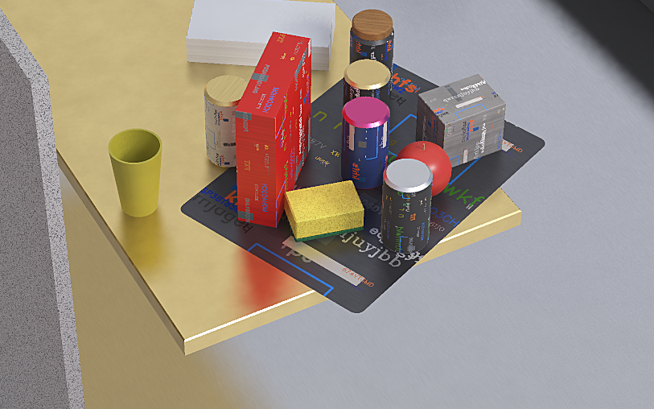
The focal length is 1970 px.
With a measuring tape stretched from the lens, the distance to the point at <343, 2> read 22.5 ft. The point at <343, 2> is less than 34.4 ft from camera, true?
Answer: Yes.
